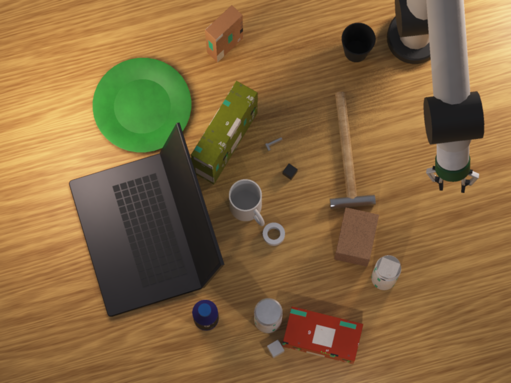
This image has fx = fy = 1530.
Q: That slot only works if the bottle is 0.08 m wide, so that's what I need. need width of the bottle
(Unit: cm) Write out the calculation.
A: Distance ≈ 359.3 cm
Edges: (192, 315), (218, 315)
Size in pixels = 218 − 192 = 26 px
Physical size = distance × size in pixels ÷ focal length = 359.3 × 26 ÷ 1530 = 6.1 cm
